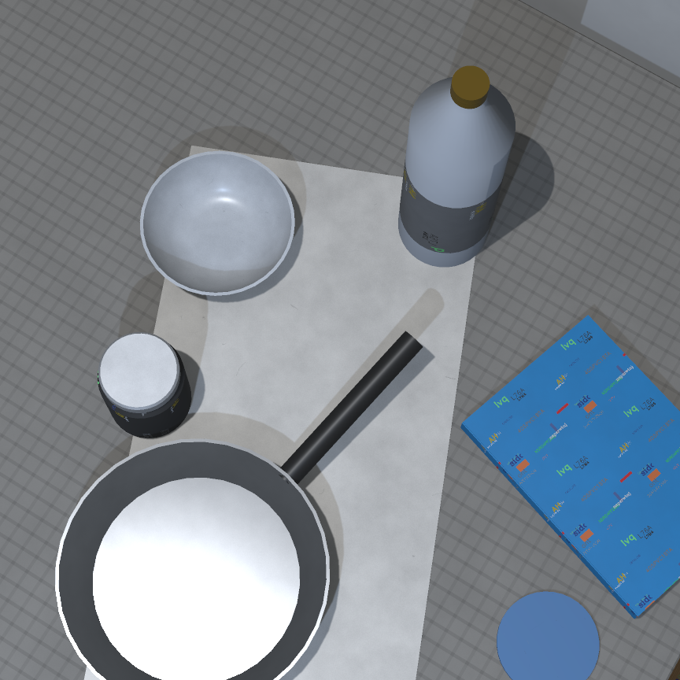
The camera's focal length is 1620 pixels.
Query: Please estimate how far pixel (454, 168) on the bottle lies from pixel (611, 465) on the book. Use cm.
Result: 34
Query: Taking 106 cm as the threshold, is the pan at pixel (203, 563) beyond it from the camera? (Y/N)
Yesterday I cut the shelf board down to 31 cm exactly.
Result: Y.
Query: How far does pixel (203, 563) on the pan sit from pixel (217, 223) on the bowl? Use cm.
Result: 33
